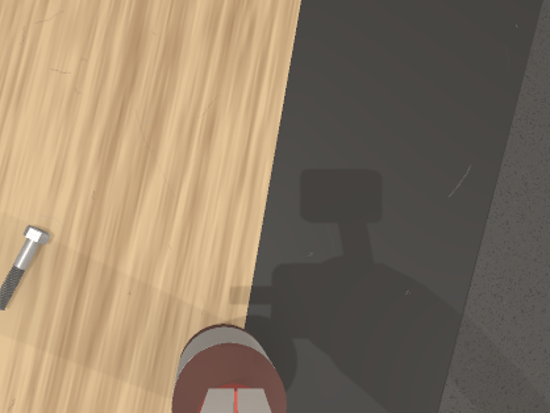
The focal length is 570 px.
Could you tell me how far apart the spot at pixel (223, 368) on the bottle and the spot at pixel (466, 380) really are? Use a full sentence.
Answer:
In the real scene, the spot at pixel (223, 368) on the bottle and the spot at pixel (466, 380) are separated by 0.931 m, point to point.
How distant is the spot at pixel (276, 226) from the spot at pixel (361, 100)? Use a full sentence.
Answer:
The straight-line distance between the spot at pixel (361, 100) and the spot at pixel (276, 226) is 0.098 m.
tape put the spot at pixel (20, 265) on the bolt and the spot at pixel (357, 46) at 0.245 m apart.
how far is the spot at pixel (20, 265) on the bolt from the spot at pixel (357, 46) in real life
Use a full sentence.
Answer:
Taking depth into account, the spot at pixel (20, 265) on the bolt and the spot at pixel (357, 46) are 0.245 m apart.
